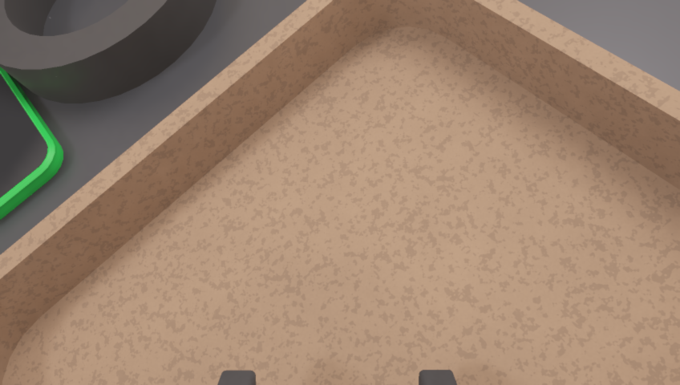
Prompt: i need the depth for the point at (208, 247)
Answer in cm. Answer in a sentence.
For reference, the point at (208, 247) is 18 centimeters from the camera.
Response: The camera is 18 centimeters from the point at (208, 247).

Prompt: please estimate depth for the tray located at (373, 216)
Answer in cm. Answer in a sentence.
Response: That's 17 centimeters.

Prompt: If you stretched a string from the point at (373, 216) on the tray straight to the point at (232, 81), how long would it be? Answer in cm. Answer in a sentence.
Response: I get 7 centimeters.

